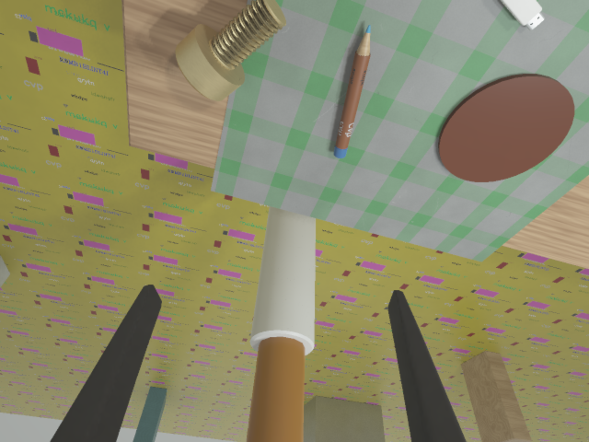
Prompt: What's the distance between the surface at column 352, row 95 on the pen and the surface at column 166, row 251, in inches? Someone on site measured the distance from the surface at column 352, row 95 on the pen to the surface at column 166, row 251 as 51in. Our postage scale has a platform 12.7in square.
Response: Straight line: 51in.

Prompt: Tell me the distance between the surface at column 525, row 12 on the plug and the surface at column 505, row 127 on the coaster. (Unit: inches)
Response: I get 3in.

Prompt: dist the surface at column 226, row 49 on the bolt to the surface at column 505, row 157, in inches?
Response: Straight line: 8.3in.

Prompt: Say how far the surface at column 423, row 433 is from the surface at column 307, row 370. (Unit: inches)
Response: Straight line: 91.6in.

